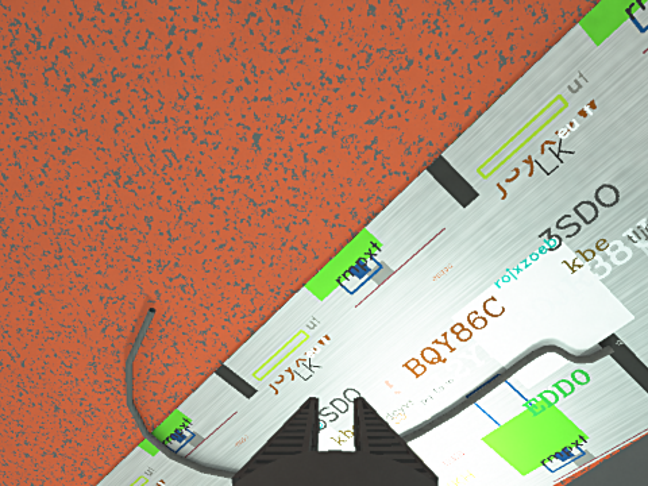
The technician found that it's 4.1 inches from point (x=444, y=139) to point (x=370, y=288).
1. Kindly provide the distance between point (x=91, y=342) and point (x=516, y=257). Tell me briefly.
Straight line: 12.3 inches.
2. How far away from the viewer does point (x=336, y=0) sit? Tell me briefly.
8.4 inches.
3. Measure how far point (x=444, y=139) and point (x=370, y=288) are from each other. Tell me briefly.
4.1 inches, going by the figure you gave.
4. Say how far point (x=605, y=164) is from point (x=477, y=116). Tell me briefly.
3 inches
